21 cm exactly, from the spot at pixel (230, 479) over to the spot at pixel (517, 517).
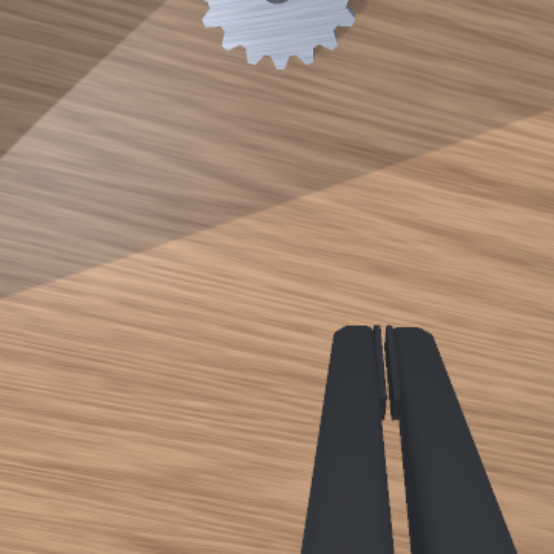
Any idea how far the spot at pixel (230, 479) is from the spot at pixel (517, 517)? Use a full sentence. Taking depth into account, the spot at pixel (230, 479) and the spot at pixel (517, 517) are 21 cm apart.
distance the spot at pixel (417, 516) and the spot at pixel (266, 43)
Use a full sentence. Taking depth into account, the spot at pixel (417, 516) and the spot at pixel (266, 43) are 23.9 cm apart.
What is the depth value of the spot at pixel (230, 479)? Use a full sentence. The scene depth at the spot at pixel (230, 479) is 47.5 cm.
